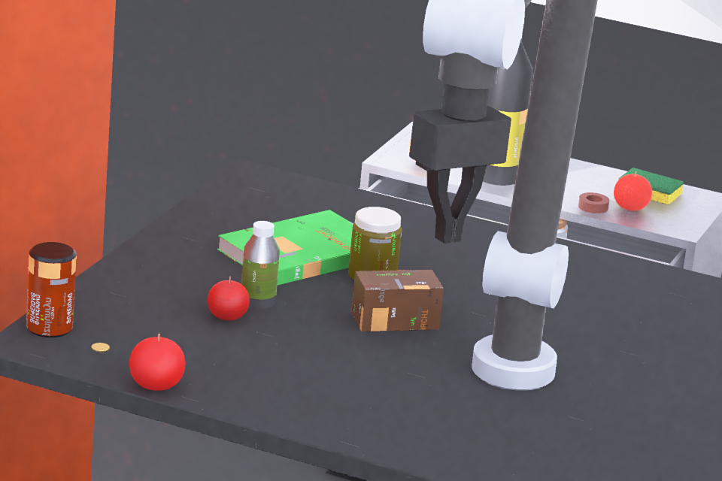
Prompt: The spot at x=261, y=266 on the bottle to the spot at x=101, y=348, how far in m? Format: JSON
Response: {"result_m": 0.28}

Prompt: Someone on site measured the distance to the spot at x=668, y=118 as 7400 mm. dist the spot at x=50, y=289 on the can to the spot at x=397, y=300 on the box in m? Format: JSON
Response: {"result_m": 0.5}

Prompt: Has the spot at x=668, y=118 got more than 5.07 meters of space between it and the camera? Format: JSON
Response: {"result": true}

